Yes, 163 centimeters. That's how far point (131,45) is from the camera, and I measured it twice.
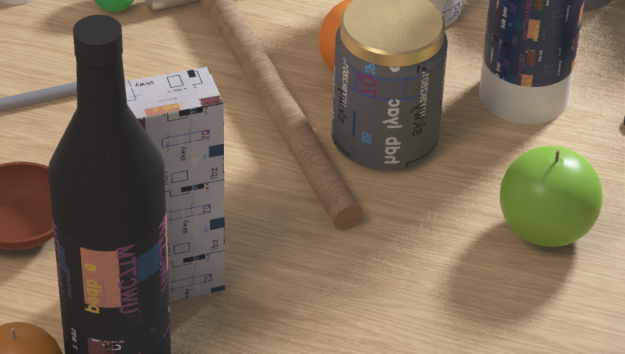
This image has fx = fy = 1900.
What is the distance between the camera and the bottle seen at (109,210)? 122 centimeters.
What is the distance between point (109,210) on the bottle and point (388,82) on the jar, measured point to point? 32 centimeters.
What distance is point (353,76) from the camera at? 146 centimeters.
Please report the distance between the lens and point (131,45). 163 centimeters.
